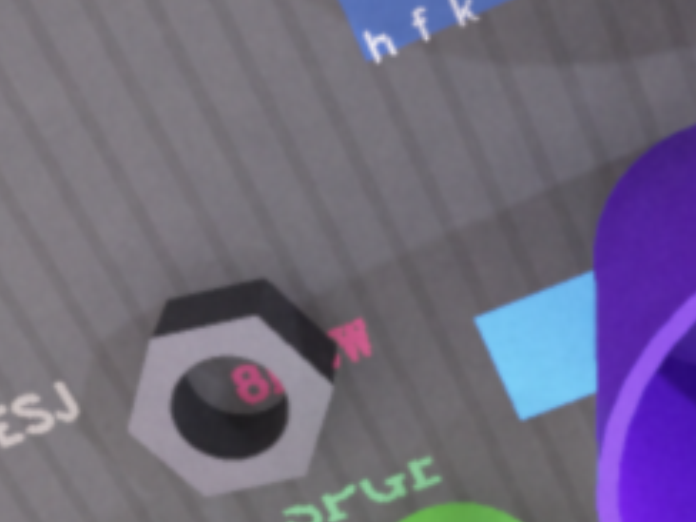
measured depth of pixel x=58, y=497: 301 mm
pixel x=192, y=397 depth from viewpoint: 286 mm
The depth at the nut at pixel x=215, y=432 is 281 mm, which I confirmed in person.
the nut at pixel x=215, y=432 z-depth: 281 mm
